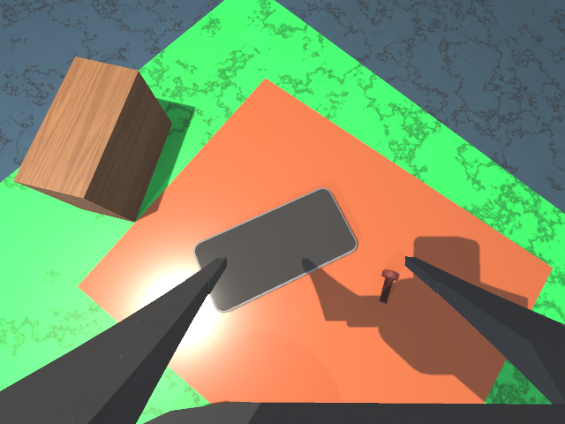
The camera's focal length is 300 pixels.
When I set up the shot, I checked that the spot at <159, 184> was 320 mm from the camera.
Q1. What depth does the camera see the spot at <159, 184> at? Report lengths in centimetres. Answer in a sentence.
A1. The spot at <159, 184> sits 32 cm from the camera.

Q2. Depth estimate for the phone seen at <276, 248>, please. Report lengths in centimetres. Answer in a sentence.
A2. The camera is separated from the phone seen at <276, 248> by 29.5 cm.

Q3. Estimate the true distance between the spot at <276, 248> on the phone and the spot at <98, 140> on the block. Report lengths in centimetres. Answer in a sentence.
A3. A straight line from the spot at <276, 248> on the phone to the spot at <98, 140> on the block would be 17.8 cm long.

